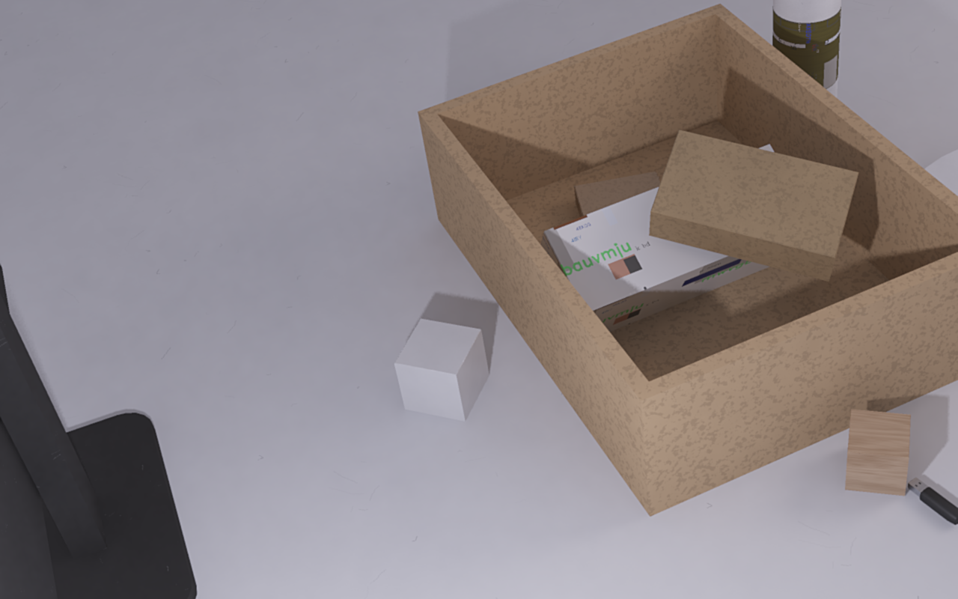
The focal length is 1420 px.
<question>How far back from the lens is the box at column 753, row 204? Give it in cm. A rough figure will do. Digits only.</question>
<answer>108</answer>
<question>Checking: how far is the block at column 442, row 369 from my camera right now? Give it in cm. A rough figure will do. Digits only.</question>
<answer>108</answer>
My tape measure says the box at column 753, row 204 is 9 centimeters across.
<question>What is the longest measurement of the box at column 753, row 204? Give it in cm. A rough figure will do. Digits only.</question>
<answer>15</answer>
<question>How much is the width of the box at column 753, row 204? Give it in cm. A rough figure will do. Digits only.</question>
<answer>9</answer>
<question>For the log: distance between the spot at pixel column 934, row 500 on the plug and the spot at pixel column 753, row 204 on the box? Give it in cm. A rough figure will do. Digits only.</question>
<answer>26</answer>
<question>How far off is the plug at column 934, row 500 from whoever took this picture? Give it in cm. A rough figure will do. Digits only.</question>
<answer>102</answer>
